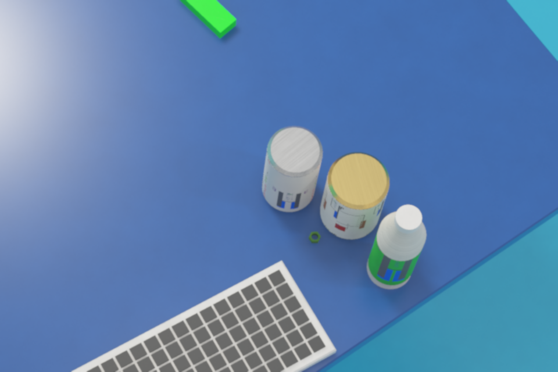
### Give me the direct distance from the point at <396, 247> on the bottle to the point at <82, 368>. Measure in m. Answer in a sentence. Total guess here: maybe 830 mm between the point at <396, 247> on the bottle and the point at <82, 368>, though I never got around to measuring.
The direct distance between the point at <396, 247> on the bottle and the point at <82, 368> works out to 0.4 m.

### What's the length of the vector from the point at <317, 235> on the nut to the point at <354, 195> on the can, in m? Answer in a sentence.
The segment joining the point at <317, 235> on the nut and the point at <354, 195> on the can has a length of 0.11 m.

